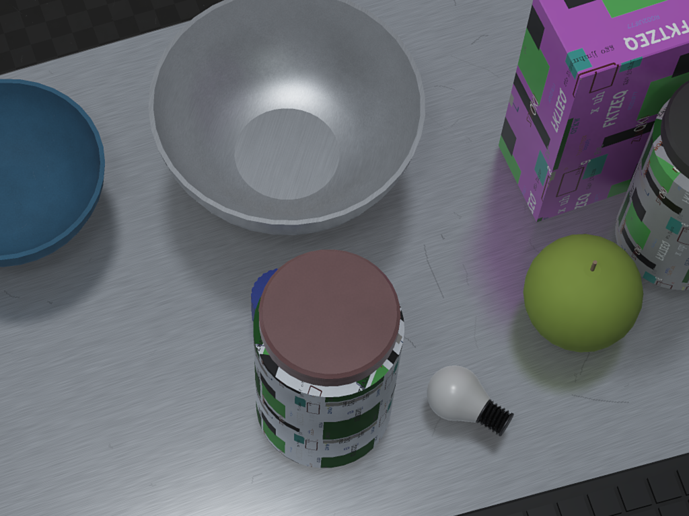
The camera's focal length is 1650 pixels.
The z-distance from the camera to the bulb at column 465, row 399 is 98.6 cm.
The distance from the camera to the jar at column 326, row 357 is 87.1 cm.
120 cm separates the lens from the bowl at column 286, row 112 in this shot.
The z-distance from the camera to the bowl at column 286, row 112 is 120 cm.
